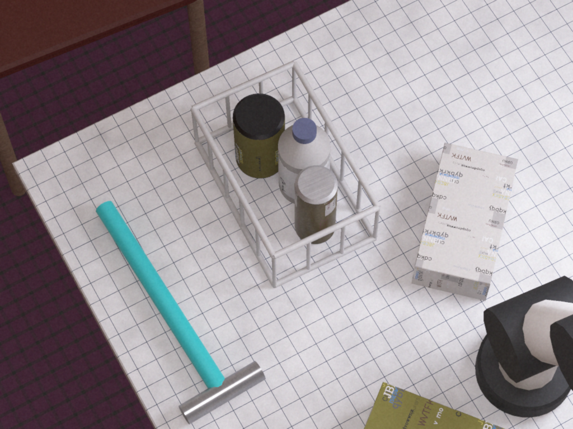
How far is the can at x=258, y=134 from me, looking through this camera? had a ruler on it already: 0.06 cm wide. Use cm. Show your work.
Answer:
0.06 cm can't be right, so I'll go by the picture.
Physical size ≈ 6.1 cm
Endpoints: (234, 136), (280, 135)
Size in the image = √((280 - 234)² + (136 - 135)²) = 46 px
Focal length ≈ 1660 px
Depth = focal length · physical size / size in the image = 1660 · 6.1 / 46 = 220.1 cm
